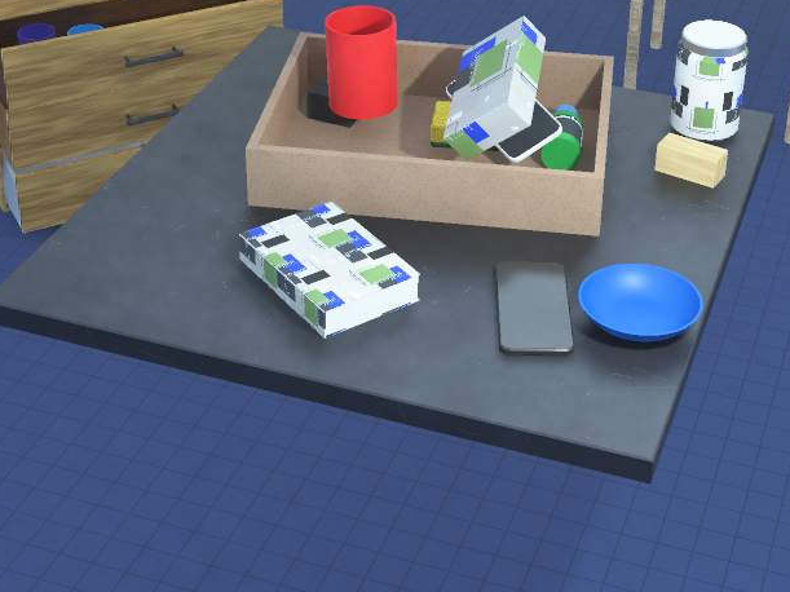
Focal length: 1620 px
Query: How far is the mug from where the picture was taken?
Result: The depth is 6.2 feet.
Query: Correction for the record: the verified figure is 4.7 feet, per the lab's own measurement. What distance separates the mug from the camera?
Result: 4.7 feet, going by the figure you gave.
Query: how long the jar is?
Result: 0.4 feet.
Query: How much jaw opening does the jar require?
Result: 0.2 feet
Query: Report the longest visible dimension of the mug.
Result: 0.3 feet end to end.
